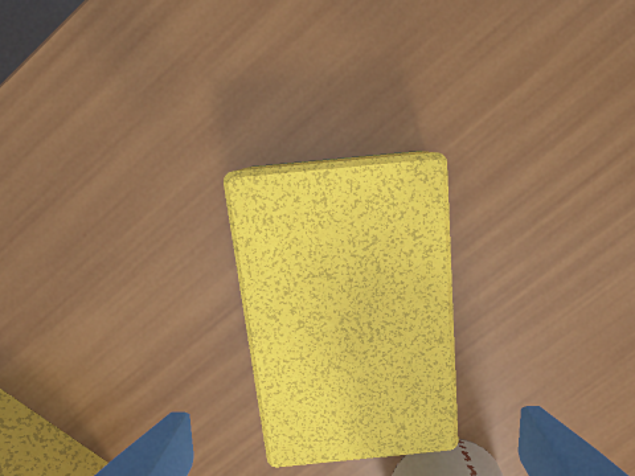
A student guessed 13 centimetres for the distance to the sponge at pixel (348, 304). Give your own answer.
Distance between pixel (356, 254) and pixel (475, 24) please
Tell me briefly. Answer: The segment joining pixel (356, 254) and pixel (475, 24) has a length of 9.7 centimetres.
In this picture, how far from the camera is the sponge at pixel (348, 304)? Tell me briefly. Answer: The depth of the sponge at pixel (348, 304) is 14.4 centimetres.
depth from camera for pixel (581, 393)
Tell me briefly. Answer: In camera coordinates, pixel (581, 393) has a depth of 18.3 centimetres.
